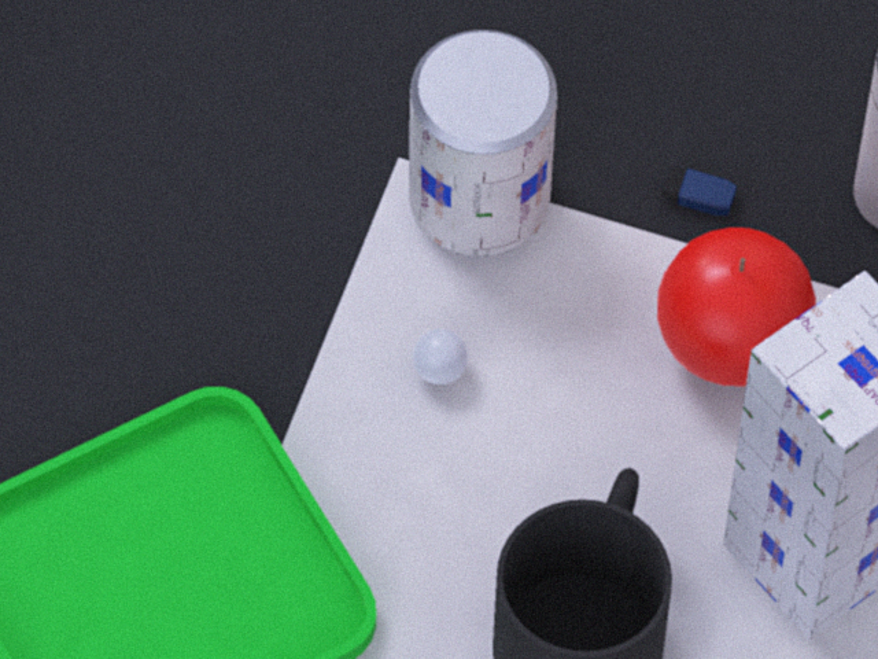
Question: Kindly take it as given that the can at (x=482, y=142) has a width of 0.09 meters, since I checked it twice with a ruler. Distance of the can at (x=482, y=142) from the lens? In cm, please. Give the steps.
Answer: True size = 9.0 cm, as given
Endpoints: (409, 141), (553, 145)
Size in the image = sqrt((553 - 409)^2 + (145 - 141)^2) = 144 px
Focal length: about 4670 px
Distance = focal length * true size / size in the image = 4670 * 9.0 / 144 = 291.9 cm
